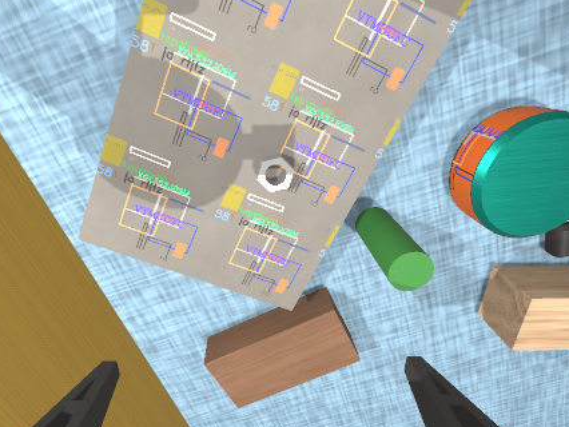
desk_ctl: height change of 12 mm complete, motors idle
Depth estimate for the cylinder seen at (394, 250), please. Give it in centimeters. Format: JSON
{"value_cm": 20.9}

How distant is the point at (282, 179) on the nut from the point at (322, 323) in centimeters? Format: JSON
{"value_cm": 12.2}

